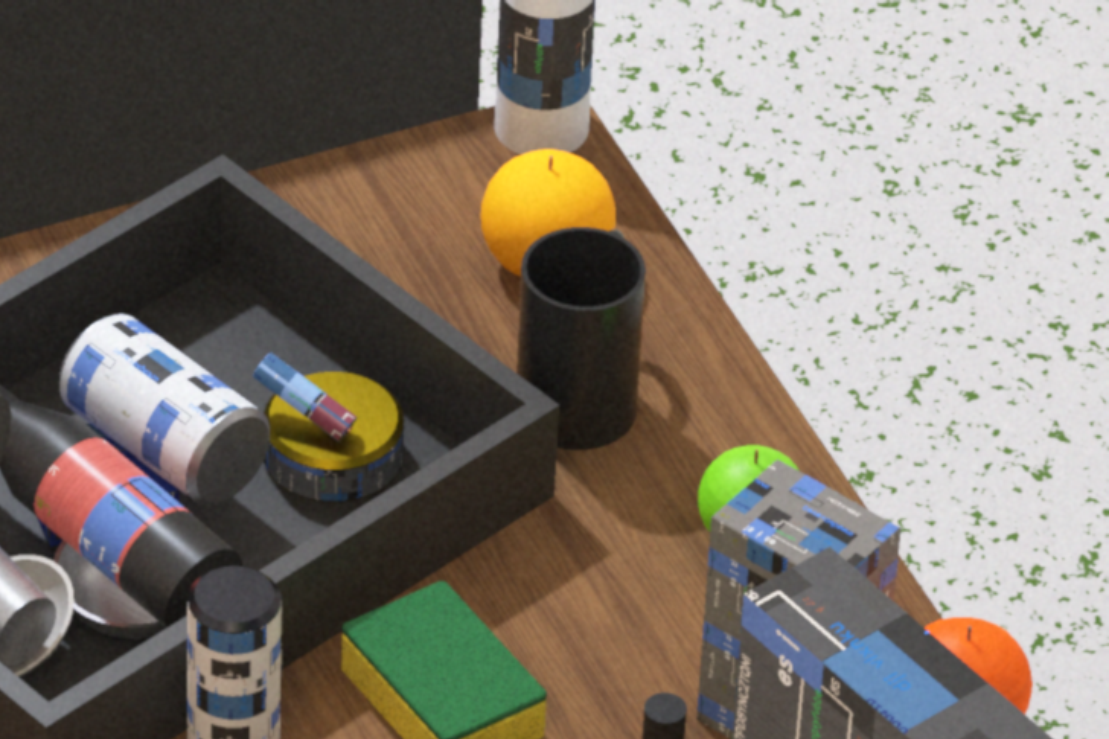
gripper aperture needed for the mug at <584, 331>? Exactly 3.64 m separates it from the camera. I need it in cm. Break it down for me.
Distance = 364.0 cm, as given
Endpoints: (519, 335), (640, 342)
Size in pixels = √((640 - 519)² + (342 - 335)²) = 121 px
Focal length ≈ 6840 px
True size = distance × size in pixels / focal length = 364.0 × 121 / 6840 = 6.4 cm
